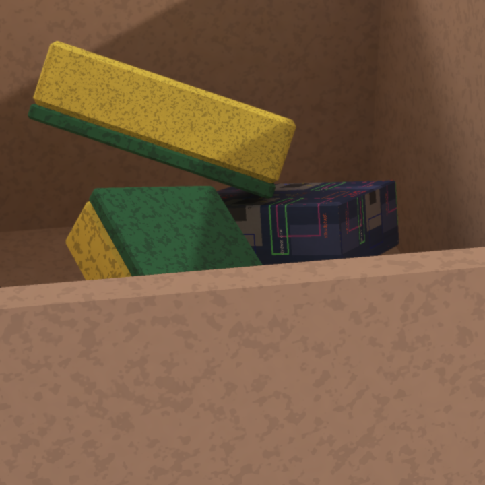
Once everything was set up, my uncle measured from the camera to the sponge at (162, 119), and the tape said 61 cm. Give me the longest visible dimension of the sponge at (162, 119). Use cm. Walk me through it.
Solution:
Depth ≈ 61.0 cm (from the question)
Opposite edges: (39, 78), (284, 160)
Span in pixels = √((284 − 39)² + (160 − 78)²) = 258 px
Focal length ≈ 1570 px
Actual span = depth × span in pixels / focal length = 61.0 × 258 / 1570 = 10.0 cm
